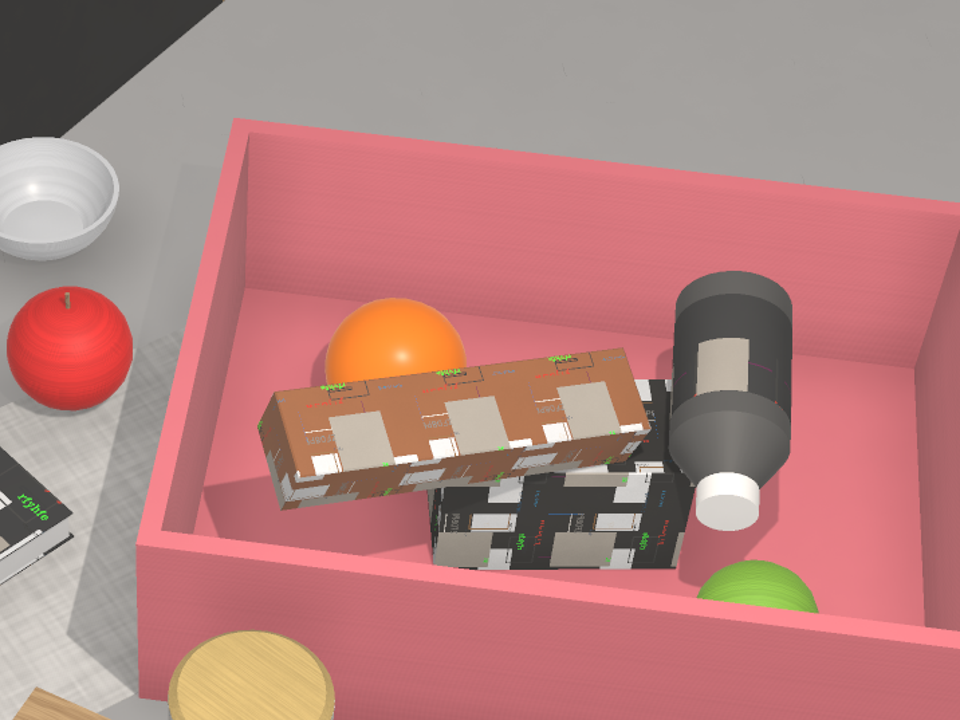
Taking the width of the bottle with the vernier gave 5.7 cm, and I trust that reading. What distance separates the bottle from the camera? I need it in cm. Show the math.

Actual span = 5.7 cm, as given
Edges: (671, 399), (790, 402)
Apparent span = sqrt((790 - 671)**2 + (402 - 399)**2) = 119 px
Focal length ~ 2470 px
Depth = focal length * actual span / apparent span = 2470 * 5.7 / 119 = 118.3 cm
